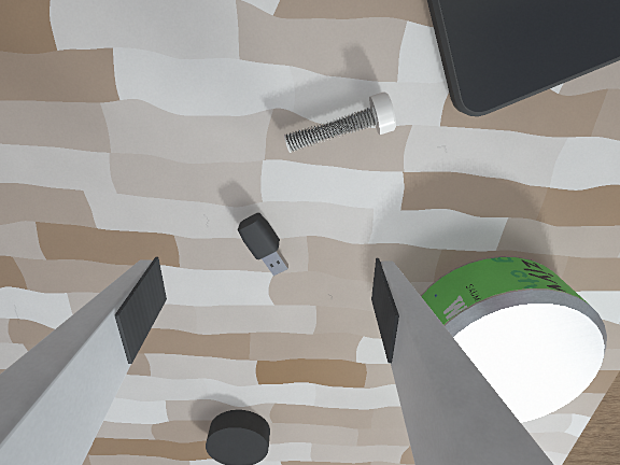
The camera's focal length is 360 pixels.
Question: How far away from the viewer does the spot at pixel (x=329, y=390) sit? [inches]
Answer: 8.8 inches.

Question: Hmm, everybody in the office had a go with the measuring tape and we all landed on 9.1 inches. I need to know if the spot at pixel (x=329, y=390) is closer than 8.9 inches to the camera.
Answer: No.

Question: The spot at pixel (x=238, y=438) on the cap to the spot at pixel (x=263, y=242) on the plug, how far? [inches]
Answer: 5.6 inches.

